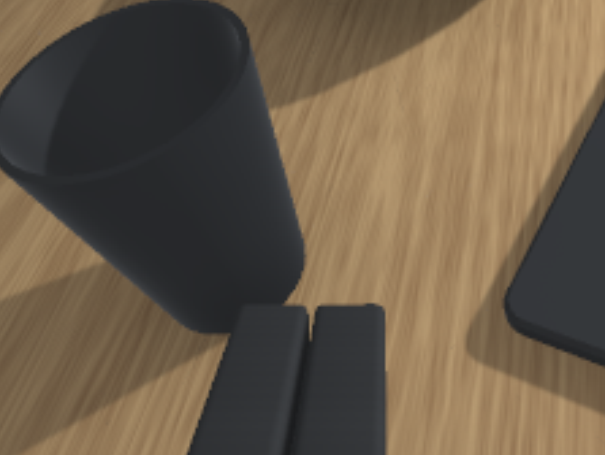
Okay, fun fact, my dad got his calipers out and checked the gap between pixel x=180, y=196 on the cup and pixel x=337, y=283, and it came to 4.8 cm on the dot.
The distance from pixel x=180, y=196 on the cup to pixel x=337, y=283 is 4.8 cm.
